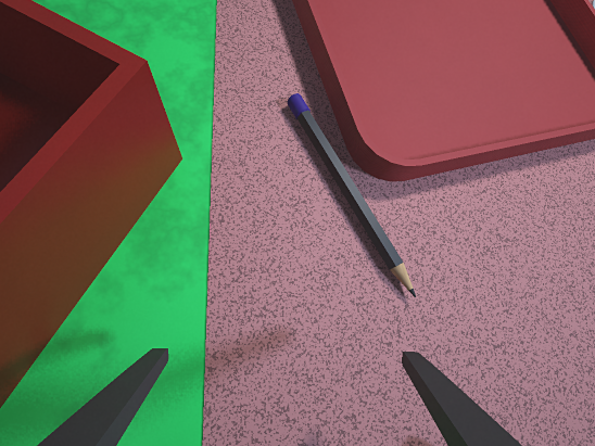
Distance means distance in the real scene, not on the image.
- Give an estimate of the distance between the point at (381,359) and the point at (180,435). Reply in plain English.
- That's roughly 0.102 m.
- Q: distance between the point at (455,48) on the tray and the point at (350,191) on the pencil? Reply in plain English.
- That's roughly 0.153 m.
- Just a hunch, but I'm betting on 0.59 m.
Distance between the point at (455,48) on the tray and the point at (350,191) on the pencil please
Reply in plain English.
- Around 0.153 m, point to point.
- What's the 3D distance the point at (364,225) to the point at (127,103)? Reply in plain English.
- I get 0.127 m.
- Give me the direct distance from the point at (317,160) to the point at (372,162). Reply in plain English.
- Approximately 0.033 m.
